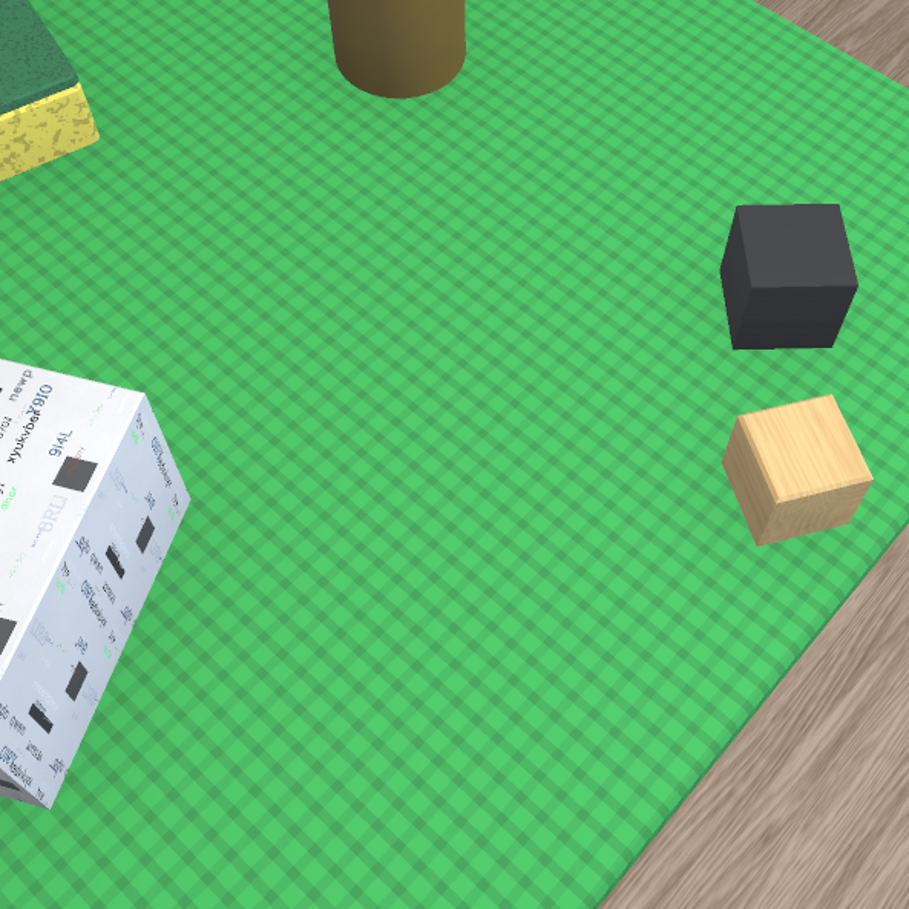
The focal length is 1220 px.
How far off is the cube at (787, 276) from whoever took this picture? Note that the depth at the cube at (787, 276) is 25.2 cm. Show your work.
Distance ≈ 25.2 cm, as given
Answer: 25.2 cm
